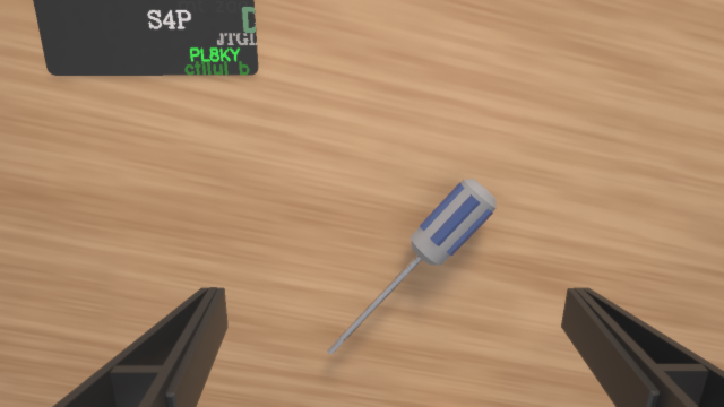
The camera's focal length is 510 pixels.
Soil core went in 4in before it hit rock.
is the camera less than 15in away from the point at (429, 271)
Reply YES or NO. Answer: YES.
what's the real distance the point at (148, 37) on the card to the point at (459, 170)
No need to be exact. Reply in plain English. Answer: Approximately 6in.
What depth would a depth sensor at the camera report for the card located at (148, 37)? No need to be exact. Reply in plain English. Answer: 8in.
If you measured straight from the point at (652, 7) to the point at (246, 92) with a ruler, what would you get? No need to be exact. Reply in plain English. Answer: Around 7in.
